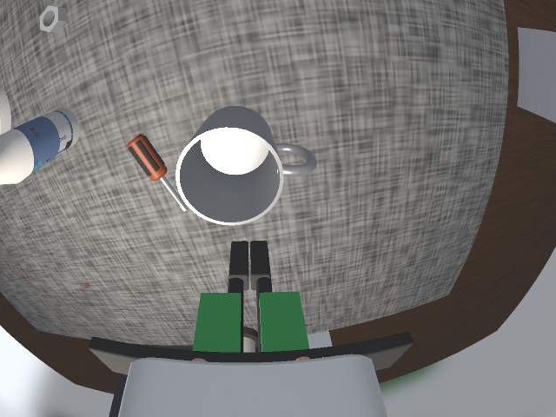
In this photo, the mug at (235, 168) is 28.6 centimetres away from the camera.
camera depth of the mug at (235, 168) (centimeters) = 28.6
